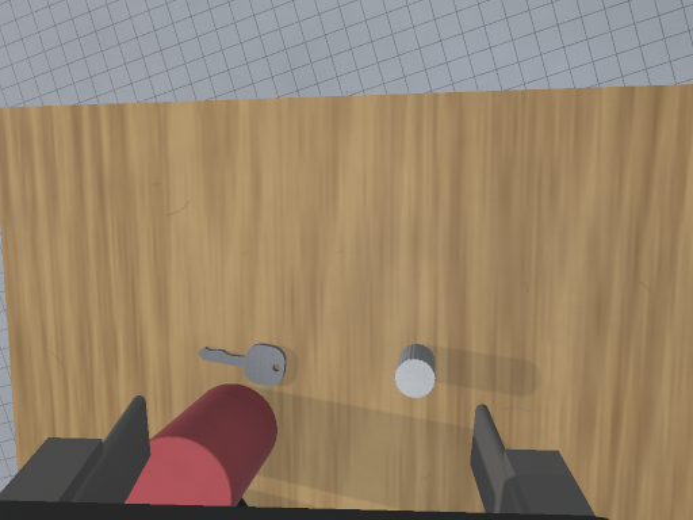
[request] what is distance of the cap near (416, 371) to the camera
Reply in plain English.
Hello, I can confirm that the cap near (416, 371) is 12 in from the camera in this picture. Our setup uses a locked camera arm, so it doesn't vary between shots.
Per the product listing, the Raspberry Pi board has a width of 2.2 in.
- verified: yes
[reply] The depth is 12 in.
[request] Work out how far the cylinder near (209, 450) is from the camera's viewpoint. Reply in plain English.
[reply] 10.9 in.
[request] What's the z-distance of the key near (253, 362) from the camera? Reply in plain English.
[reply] Depth: 13.8 in.
